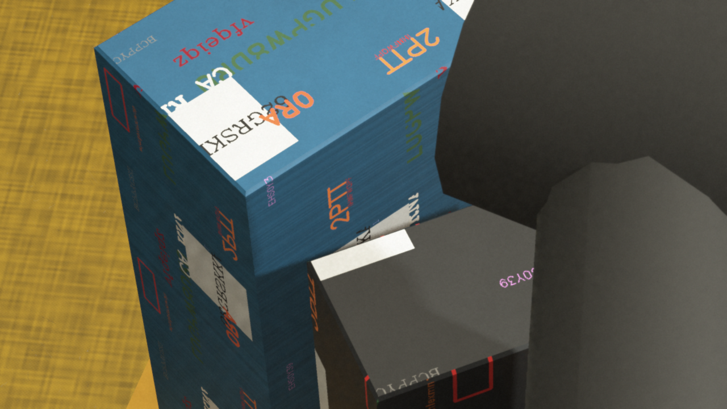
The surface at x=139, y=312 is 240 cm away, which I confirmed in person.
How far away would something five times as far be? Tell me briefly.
Going by the figure you gave, it's 1200 cm.

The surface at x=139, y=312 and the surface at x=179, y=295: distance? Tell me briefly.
A string stretched from the surface at x=139, y=312 to the surface at x=179, y=295 would measure 146.9 cm.

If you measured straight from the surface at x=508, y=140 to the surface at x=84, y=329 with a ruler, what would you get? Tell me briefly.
Measured in 3D, the distance from the surface at x=508, y=140 to the surface at x=84, y=329 is 182.8 cm.

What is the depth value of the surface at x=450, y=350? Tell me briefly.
Measured from the camera, the surface at x=450, y=350 is 77.8 cm away.

